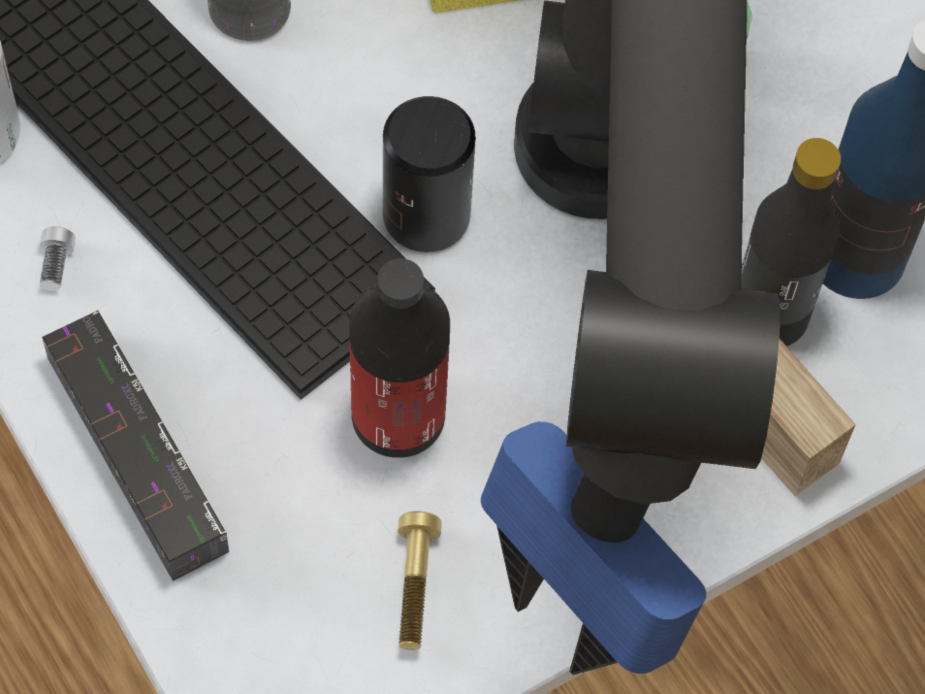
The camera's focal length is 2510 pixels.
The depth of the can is 177 centimetres.
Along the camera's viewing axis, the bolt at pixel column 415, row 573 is 174 centimetres out.
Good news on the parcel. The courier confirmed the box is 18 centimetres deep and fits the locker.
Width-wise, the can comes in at 6 centimetres.
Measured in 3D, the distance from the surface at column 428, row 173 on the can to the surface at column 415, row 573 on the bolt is 28 centimetres.
